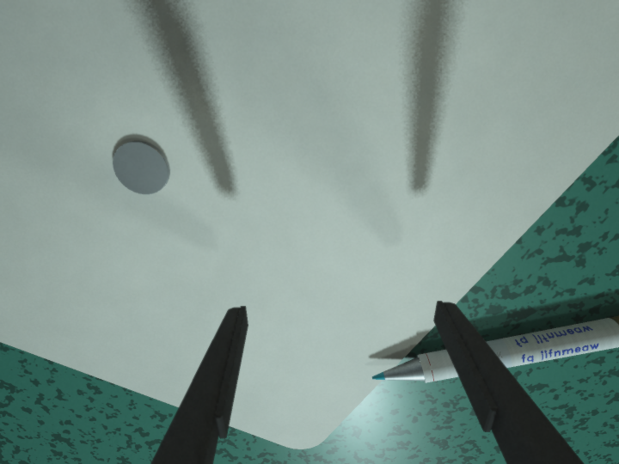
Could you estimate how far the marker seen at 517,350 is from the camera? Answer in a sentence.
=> The camera is separated from the marker seen at 517,350 by 0.159m.
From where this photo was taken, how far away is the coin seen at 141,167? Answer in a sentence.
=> The coin seen at 141,167 has a depth from the camera of 0.13m.
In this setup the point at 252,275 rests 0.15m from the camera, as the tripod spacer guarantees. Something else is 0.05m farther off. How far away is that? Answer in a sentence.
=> It works out to 0.2m.
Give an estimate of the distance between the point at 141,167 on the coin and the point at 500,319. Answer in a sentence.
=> Between the point at 141,167 on the coin and the point at 500,319, the distance is 0.157m.
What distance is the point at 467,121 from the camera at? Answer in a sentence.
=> The range from the camera to the point at 467,121 is 0.123m.
